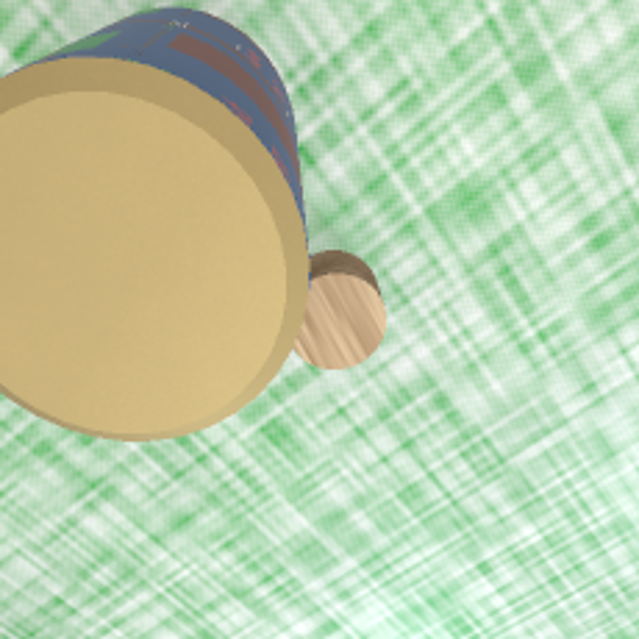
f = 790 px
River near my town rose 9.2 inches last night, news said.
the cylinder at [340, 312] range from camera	9.8 inches
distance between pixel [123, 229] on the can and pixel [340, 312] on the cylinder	4.8 inches
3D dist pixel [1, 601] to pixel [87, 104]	10.1 inches
